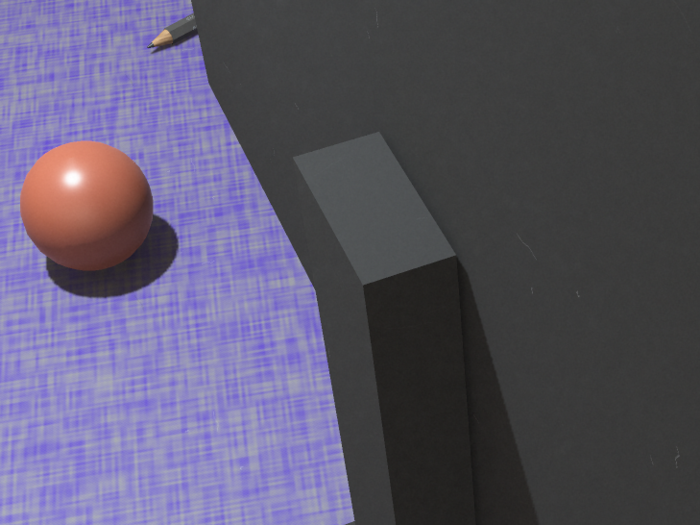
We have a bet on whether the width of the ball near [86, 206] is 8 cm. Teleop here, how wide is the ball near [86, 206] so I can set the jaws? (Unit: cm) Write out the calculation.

Depth ≈ 75.6 cm
Edge pixels: (20, 206), (153, 206)
Size in the image = 153 − 20 = 133 px
Focal length ≈ 1490 px
Real size = depth × size in the image / focal length = 75.6 × 133 / 1490 = 6.7 cm
